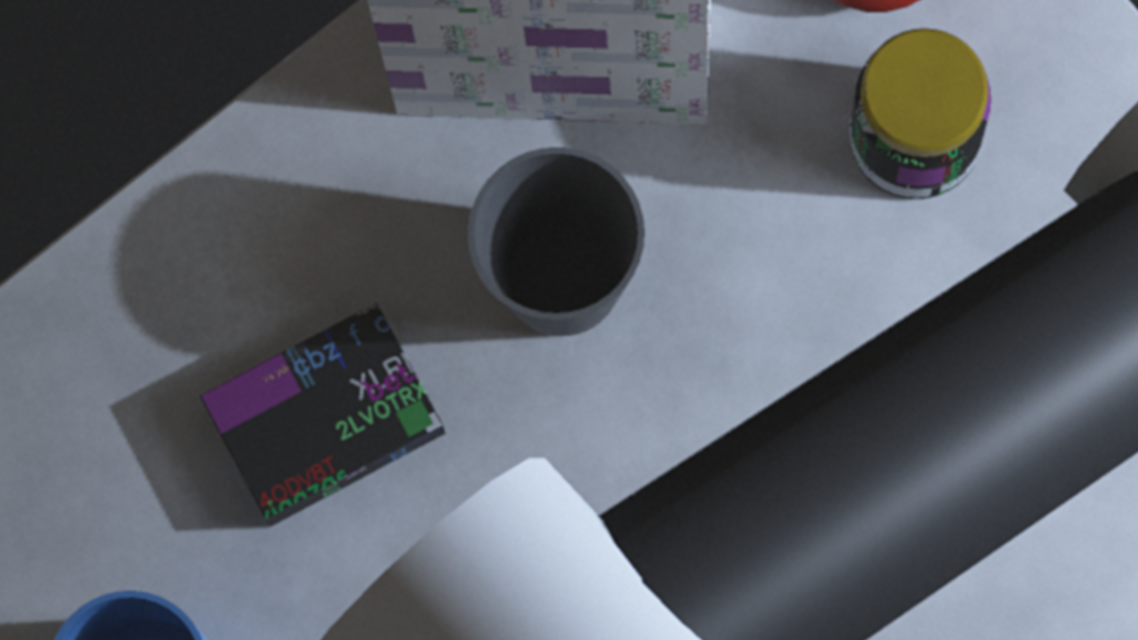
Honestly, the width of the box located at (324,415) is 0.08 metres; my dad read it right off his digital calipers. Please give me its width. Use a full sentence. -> The span of the box located at (324,415) from edge to edge is 0.08 metres.
